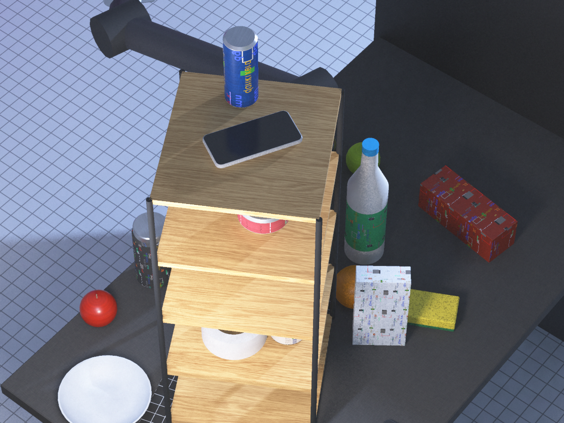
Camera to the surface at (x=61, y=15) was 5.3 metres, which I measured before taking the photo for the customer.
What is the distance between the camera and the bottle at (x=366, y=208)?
about 3.64 metres

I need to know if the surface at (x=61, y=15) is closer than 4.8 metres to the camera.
no

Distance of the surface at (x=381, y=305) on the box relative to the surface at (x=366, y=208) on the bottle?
about 0.22 metres

